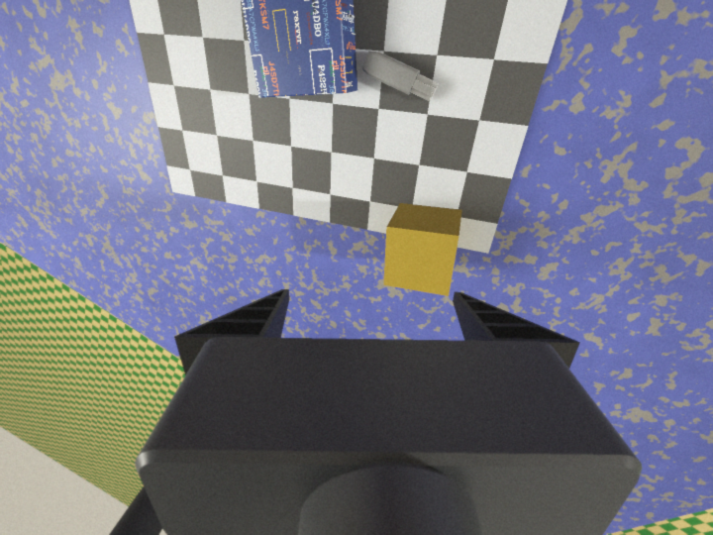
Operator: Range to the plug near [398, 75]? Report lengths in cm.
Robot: Around 22.9 centimeters.
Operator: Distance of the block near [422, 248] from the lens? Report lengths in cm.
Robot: Around 24.4 centimeters.
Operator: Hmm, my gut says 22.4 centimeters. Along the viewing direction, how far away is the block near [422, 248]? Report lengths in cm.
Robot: Around 24.4 centimeters.
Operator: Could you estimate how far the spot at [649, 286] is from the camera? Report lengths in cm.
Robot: Around 26.2 centimeters.
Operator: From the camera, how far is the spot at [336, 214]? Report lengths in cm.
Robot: Around 30.9 centimeters.
